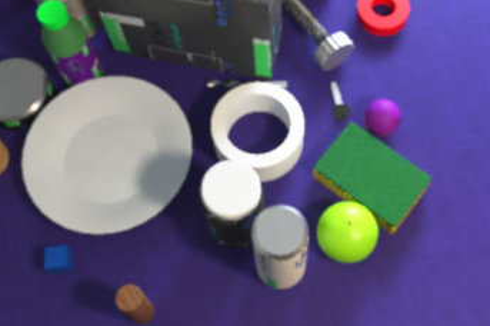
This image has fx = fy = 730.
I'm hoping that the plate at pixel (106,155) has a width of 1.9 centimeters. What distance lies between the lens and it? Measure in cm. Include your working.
True span: about 19.3 cm
Edge pixels: (23, 175), (189, 134)
Span in pixels = sqrt((189 - 23)^2 + (175 - 134)^2) = 171 px
Depth = focal length * true span / span in pixels = 730 * 19.3 / 171 = 82.4 cm
